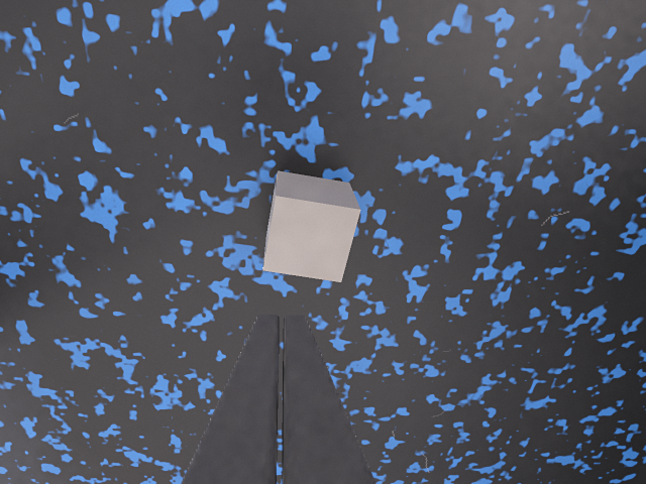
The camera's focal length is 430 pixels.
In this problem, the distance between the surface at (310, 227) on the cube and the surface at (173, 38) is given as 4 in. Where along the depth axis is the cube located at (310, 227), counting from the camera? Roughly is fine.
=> 7 in
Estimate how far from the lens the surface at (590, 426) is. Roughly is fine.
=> 12 in
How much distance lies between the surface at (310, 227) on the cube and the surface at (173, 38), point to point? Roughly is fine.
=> 4 in
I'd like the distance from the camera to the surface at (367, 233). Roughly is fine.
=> 9 in
